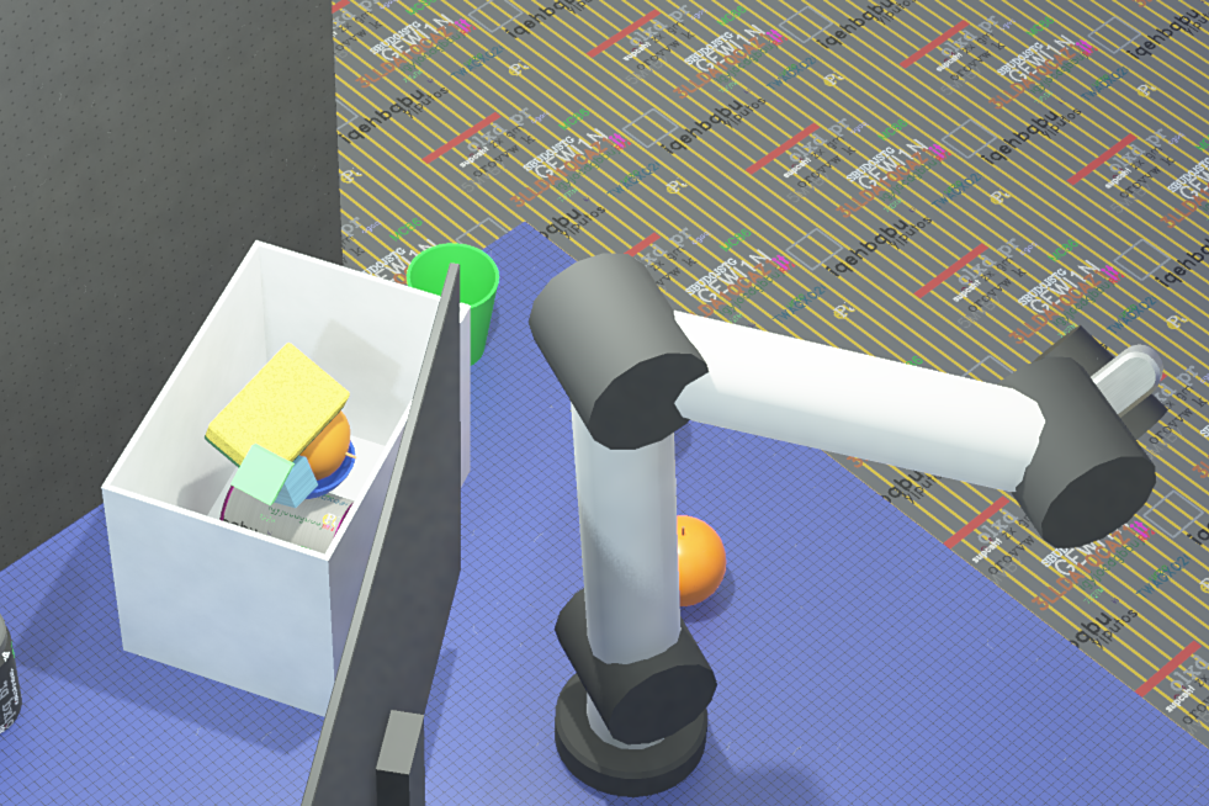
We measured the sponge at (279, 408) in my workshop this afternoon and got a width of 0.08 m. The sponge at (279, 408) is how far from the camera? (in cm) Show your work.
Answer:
Real span ≈ 8.0 cm (your figure)
Opposite edges: (245, 385), (307, 444)
Span in pixels = √((307 − 245)² + (444 − 385)²) = 86 px
Focal length ≈ 3340 px
Depth = focal length × real span / span in pixels = 3340 × 8.0 / 86 = 310.7 cm
